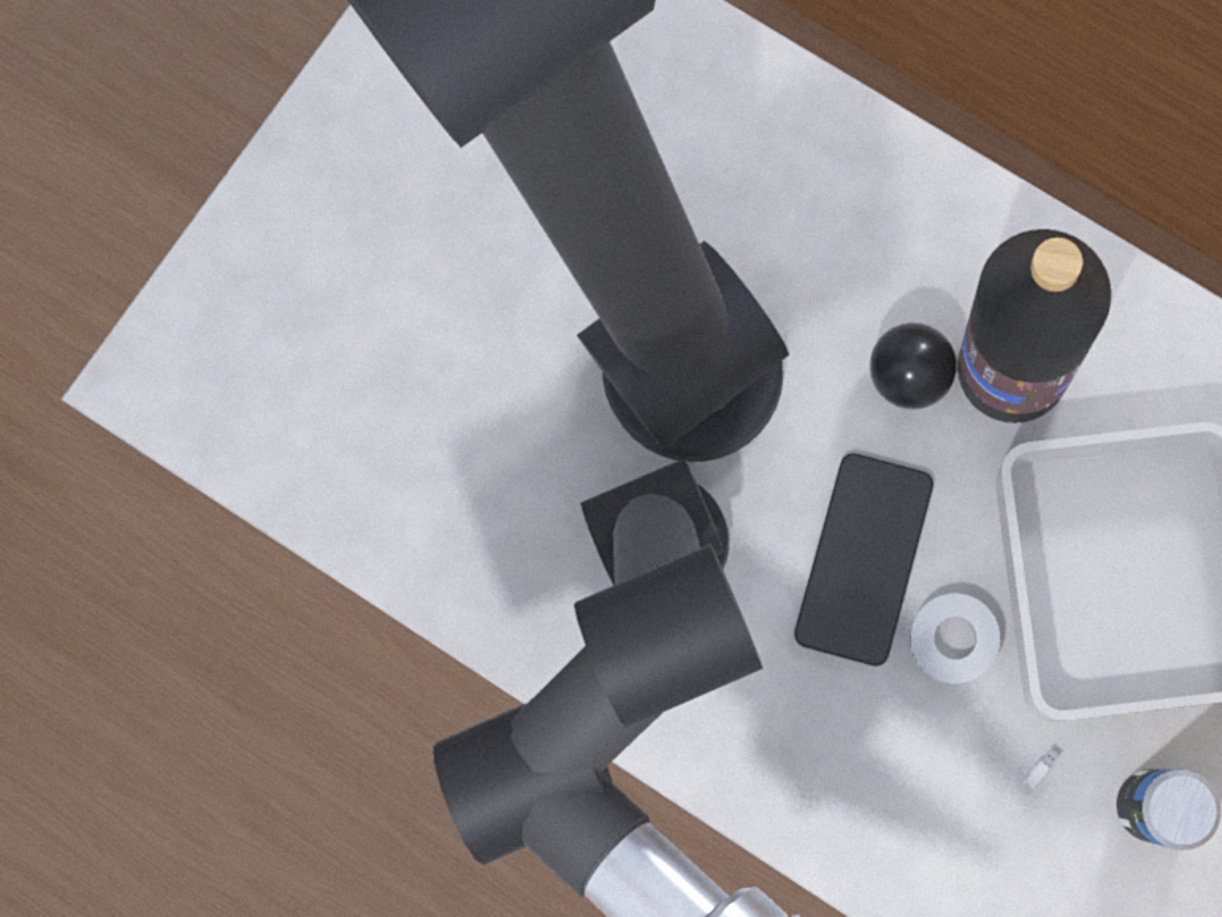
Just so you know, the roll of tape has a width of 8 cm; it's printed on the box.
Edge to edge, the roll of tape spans 8 cm.
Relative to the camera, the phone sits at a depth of 168 cm.
